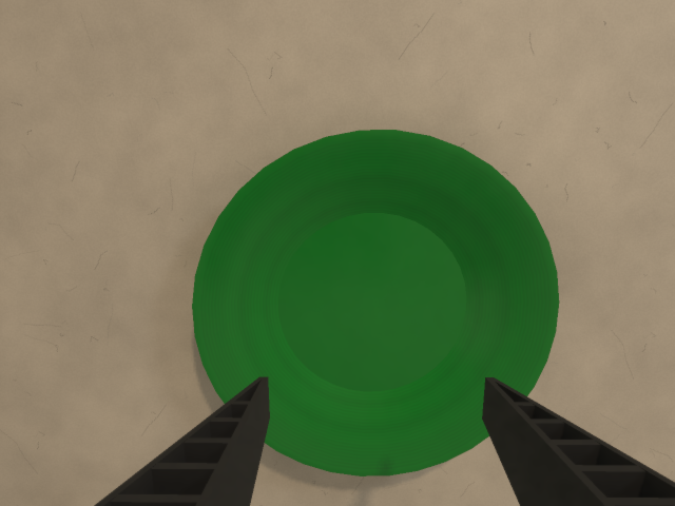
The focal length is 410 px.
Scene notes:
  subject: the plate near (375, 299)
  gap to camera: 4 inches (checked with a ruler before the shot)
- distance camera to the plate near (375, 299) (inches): 4
